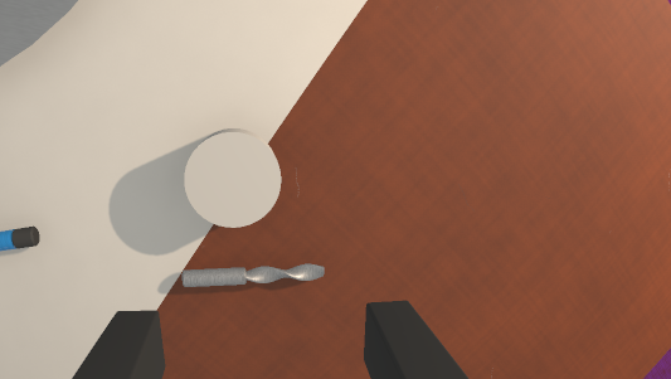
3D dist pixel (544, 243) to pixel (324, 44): 17 centimeters.
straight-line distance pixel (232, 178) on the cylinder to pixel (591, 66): 21.4 centimeters.
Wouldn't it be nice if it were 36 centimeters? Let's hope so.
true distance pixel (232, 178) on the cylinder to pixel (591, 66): 21.4 centimeters.
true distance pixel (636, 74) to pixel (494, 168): 11.6 centimeters.
